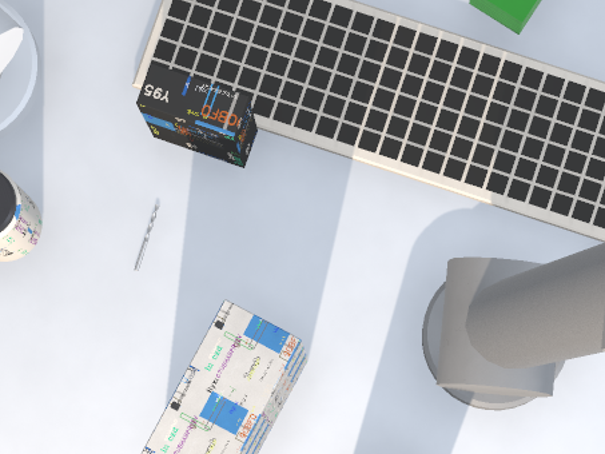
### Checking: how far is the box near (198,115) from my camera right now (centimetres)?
Approx. 195 centimeters.

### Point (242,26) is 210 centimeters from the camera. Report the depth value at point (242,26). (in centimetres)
210 centimeters.

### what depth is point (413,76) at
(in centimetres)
Approx. 209 centimeters.

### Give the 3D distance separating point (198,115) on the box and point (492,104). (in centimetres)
Approx. 28 centimeters.

